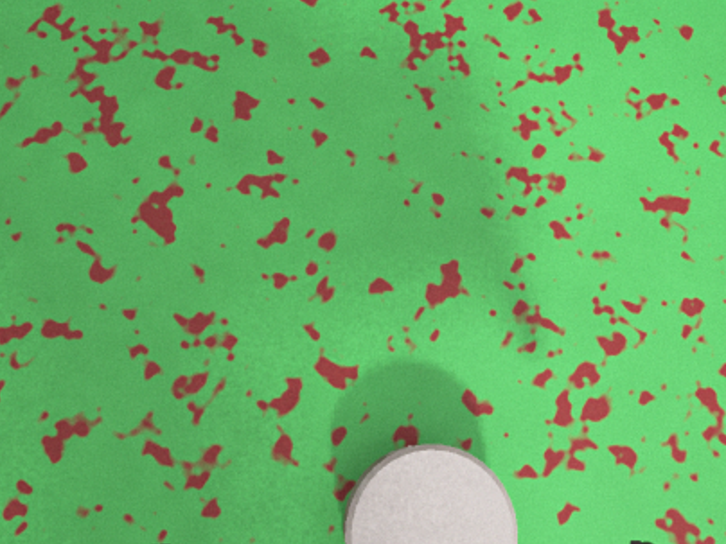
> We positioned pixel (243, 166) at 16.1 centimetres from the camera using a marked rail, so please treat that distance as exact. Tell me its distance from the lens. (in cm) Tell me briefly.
16.1 centimetres from the camera.
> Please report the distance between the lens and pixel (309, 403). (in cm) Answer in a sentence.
The depth is 15 centimetres.
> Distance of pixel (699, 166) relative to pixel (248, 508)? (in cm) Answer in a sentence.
I get 11.9 centimetres.
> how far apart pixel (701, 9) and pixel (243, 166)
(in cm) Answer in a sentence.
I get 11.3 centimetres.
